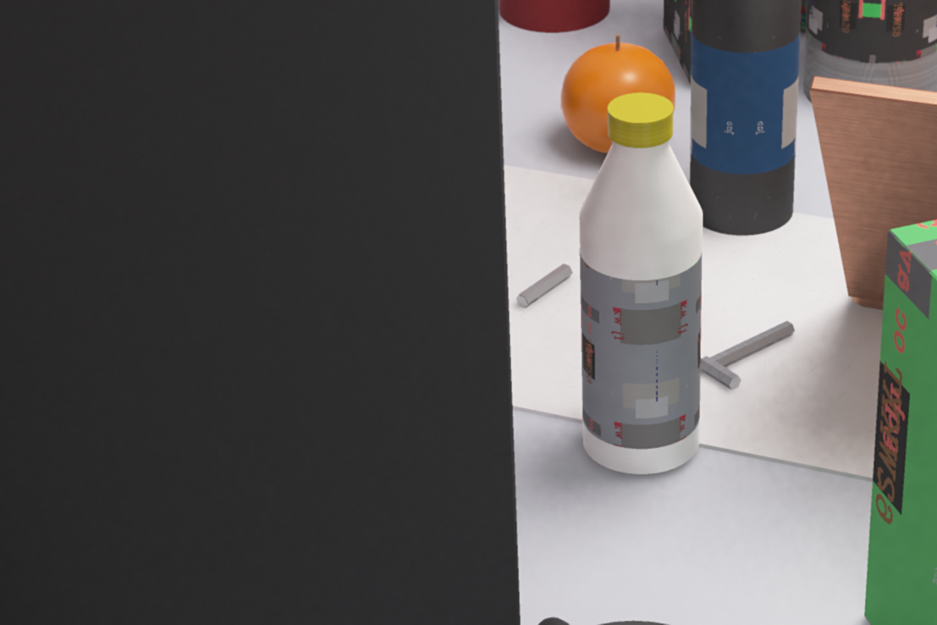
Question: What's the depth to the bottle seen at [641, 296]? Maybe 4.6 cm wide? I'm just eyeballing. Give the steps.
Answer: Physical size ~ 5.7 cm
Opposite edges: (580, 283), (701, 283)
Size in the image = 701 - 580 = 121 px
Focal length ~ 2370 px
Depth = focal length * physical size / size in the image = 2370 * 5.7 / 121 = 111.6 cm
